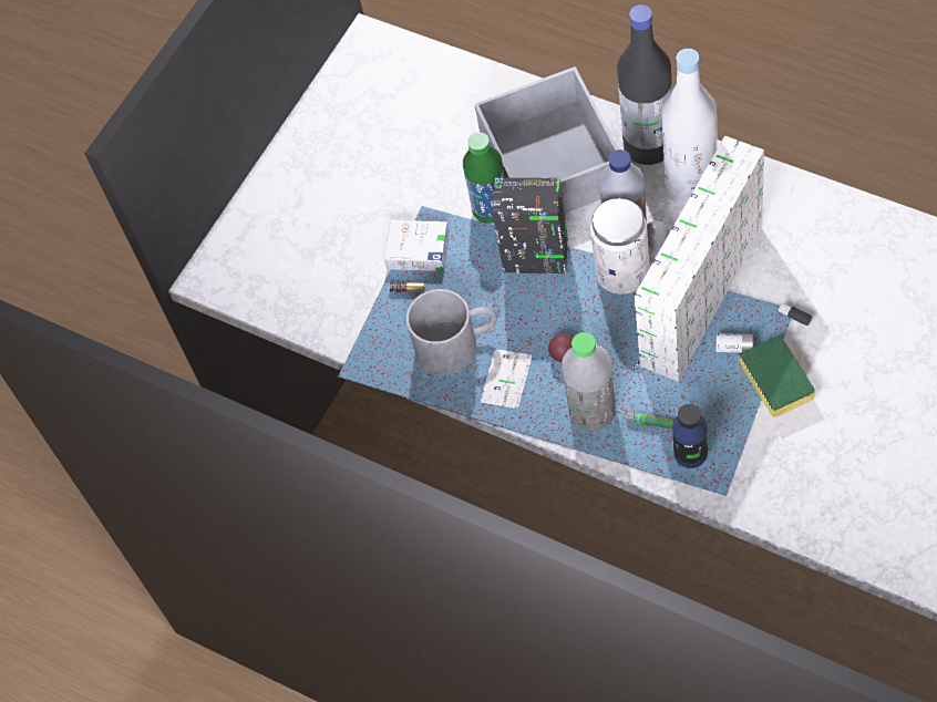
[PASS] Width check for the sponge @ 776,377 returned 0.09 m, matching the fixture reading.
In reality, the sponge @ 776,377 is 0.09 m wide.
